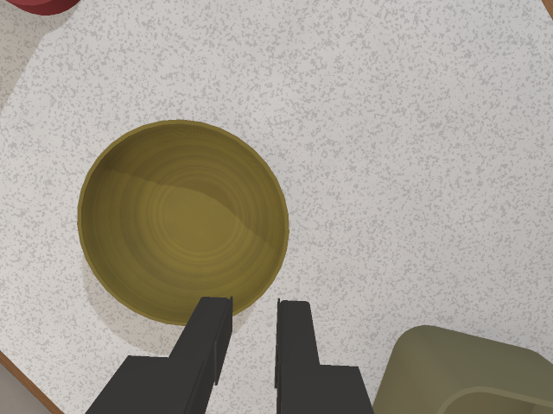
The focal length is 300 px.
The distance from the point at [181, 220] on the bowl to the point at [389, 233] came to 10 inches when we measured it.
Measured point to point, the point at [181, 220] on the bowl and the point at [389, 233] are 10 inches apart.
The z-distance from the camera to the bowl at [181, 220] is 14.4 inches.
